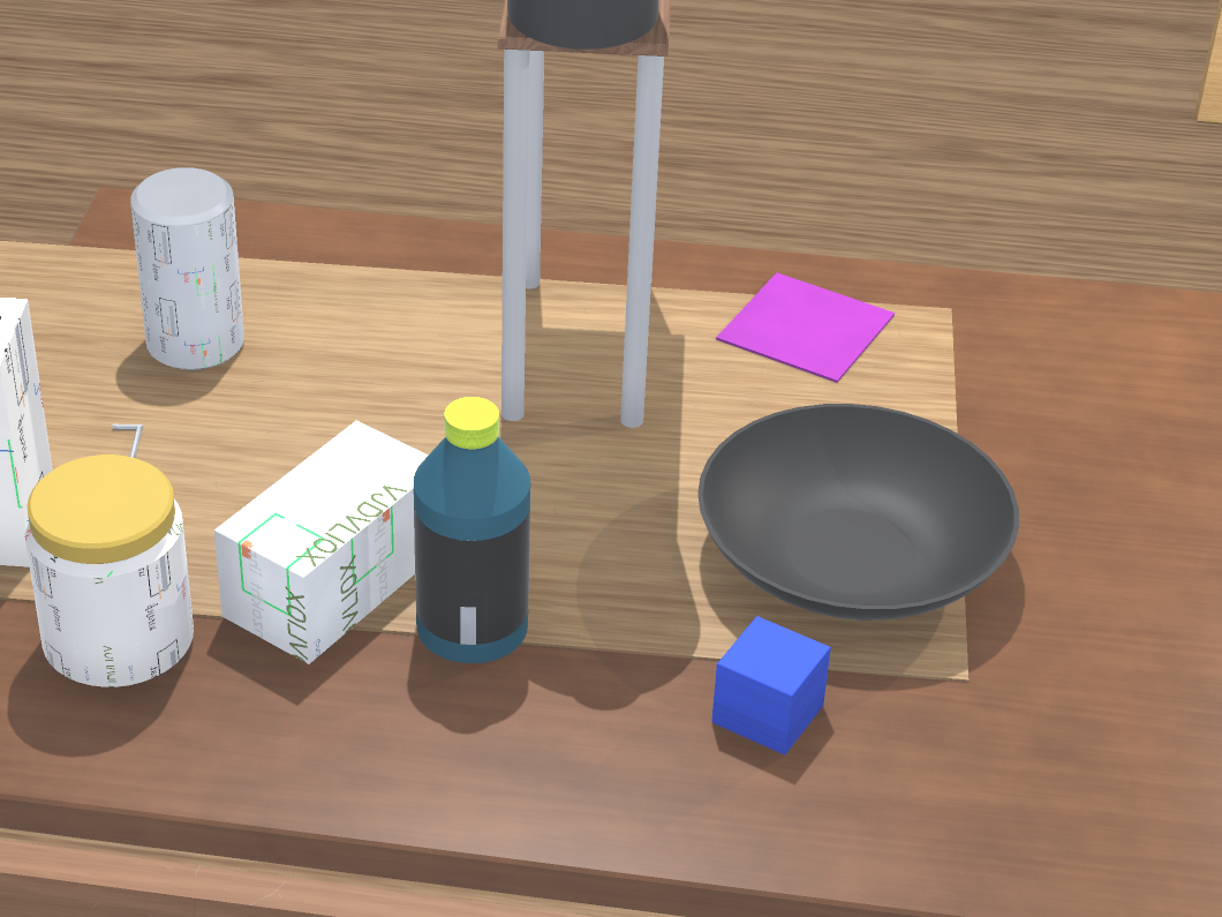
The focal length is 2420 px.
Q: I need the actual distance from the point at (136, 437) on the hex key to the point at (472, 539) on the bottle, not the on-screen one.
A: About 31 cm
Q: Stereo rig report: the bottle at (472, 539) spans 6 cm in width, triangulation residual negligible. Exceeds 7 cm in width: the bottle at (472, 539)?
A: No
